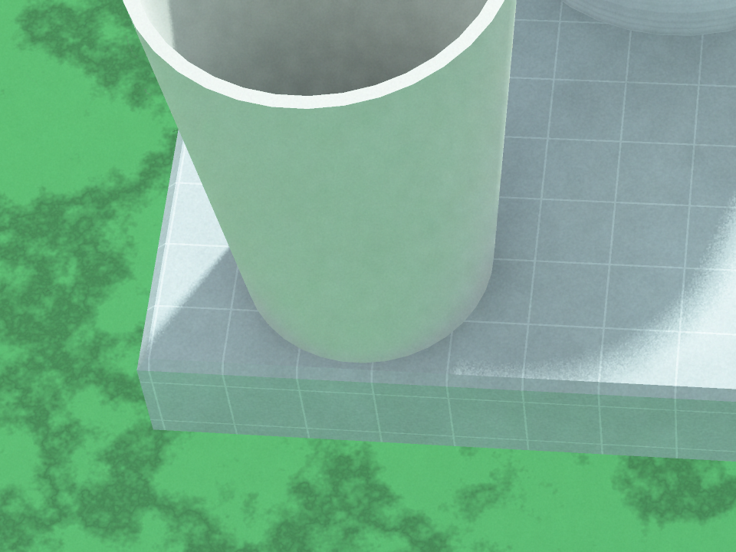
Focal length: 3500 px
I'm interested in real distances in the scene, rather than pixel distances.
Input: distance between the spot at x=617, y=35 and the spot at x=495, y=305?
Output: 7.8cm.
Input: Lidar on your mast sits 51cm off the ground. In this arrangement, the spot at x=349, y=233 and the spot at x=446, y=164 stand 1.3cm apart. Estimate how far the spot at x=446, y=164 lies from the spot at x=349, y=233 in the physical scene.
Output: 1.3cm.
